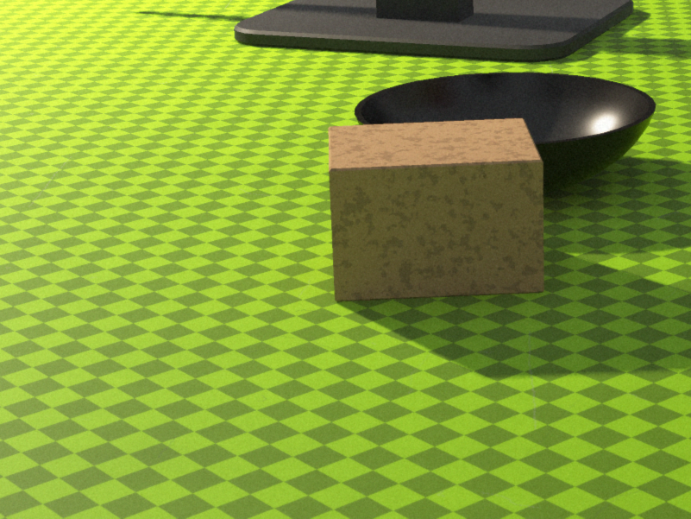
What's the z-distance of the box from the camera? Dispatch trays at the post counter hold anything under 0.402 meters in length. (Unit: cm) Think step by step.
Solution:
Real size ≈ 7.6 cm
Edges: (330, 214), (542, 204)
Size in pixels = √((542 − 330)² + (214 − 204)²) = 212 px
Focal length ≈ 1750 px
Depth = focal length × real size ÷ size in pixels = 1750 × 7.6 ÷ 212 = 62.7 cm
